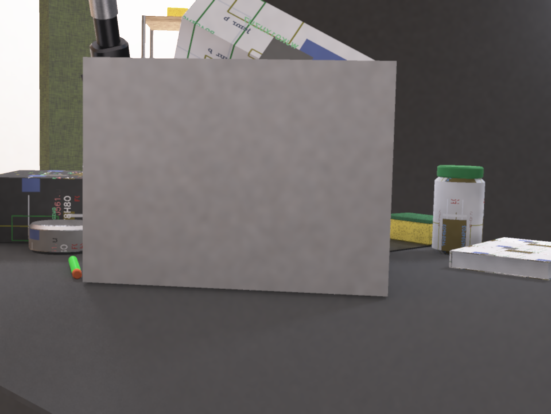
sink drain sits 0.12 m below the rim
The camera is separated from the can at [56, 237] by 0.94 m.
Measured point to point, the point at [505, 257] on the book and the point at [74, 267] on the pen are 0.48 m apart.
